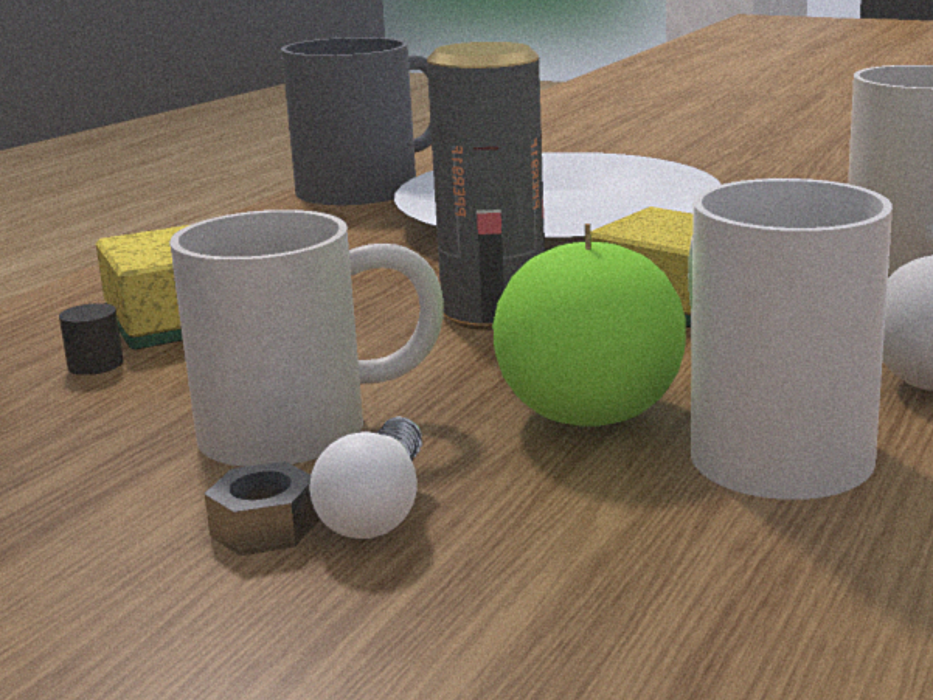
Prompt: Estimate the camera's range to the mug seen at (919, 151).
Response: about 25.8 inches

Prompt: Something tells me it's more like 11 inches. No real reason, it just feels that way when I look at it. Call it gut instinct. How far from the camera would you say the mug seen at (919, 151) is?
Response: about 25.8 inches

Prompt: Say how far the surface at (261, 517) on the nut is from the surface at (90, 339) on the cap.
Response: about 7.7 inches

